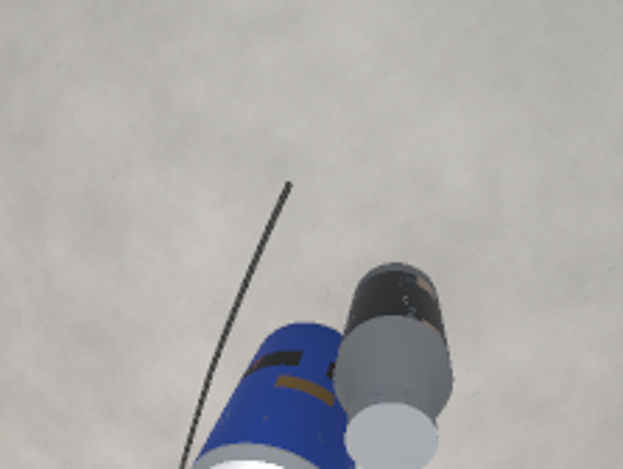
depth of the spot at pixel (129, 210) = 285 millimeters.
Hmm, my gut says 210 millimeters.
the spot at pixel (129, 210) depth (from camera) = 285 millimeters.
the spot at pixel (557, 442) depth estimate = 272 millimeters.
